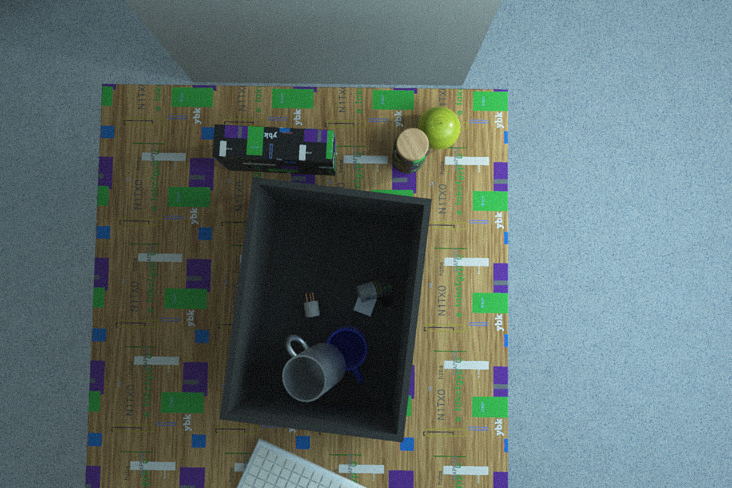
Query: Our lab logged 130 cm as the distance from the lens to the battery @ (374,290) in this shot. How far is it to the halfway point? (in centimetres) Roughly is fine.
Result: That would be 65 cm.
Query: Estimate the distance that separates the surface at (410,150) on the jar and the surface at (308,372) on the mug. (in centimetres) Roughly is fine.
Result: 46 cm
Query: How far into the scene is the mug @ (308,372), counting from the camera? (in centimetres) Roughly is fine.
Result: The depth is 126 cm.
